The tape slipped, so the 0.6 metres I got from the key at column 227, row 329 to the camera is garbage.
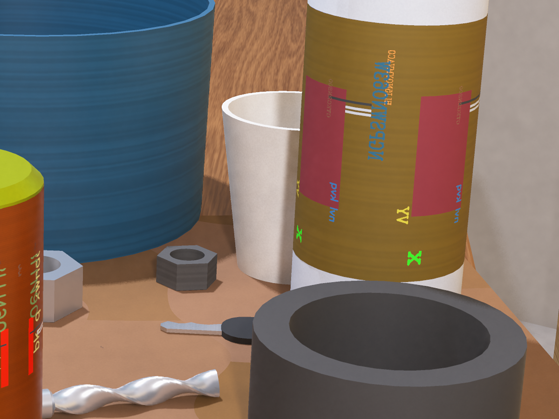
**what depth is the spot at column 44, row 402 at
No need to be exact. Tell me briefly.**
About 0.62 metres from the camera.

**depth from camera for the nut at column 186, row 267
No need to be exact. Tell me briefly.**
About 0.76 metres.

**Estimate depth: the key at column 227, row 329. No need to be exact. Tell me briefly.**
0.72 metres.

